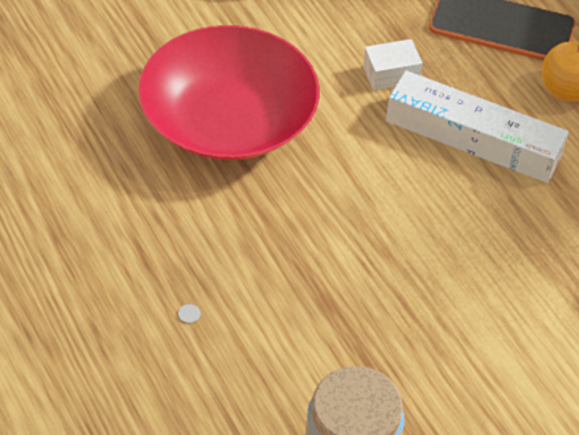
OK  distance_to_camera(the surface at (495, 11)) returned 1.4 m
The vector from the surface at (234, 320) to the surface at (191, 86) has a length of 0.26 m.
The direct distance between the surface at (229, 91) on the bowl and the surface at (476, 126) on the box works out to 0.23 m.
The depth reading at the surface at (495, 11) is 1.4 m.
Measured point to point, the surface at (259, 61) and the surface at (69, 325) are 0.32 m apart.
